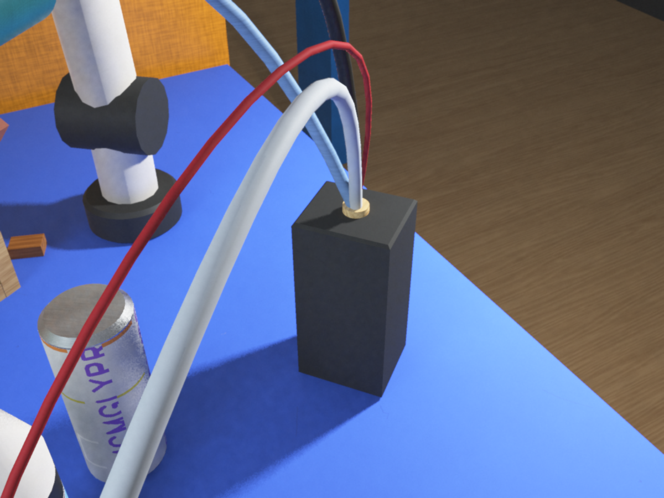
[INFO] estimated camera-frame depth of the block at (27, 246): 64.4cm.
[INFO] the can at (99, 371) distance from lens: 39.2cm.
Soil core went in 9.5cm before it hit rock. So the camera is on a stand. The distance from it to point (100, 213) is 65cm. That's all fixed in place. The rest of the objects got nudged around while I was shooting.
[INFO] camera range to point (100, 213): 65cm.
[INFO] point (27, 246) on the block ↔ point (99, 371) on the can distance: 30.2cm.
